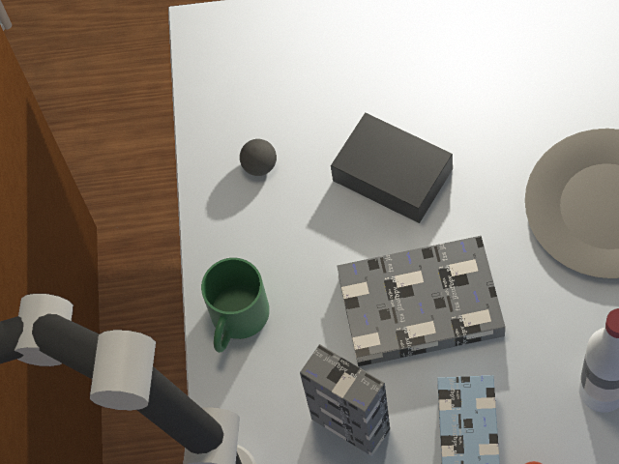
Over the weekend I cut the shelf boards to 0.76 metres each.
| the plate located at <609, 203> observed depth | 2.1 metres |
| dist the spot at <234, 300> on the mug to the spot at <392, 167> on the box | 0.27 metres |
